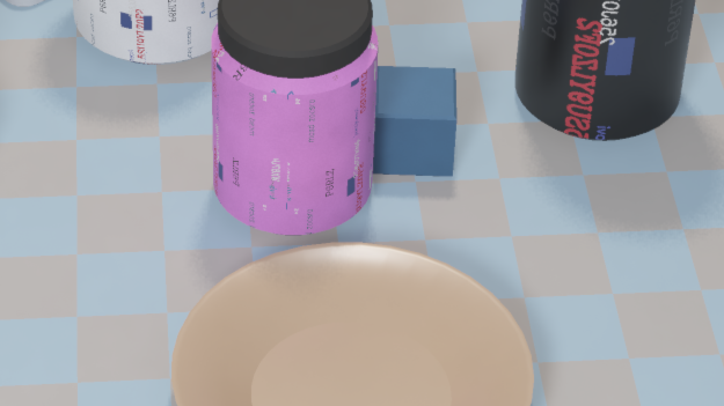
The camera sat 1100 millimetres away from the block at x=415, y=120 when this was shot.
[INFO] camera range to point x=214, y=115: 1067 millimetres
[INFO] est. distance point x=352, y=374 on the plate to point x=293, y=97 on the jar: 125 millimetres
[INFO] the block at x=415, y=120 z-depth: 1100 millimetres
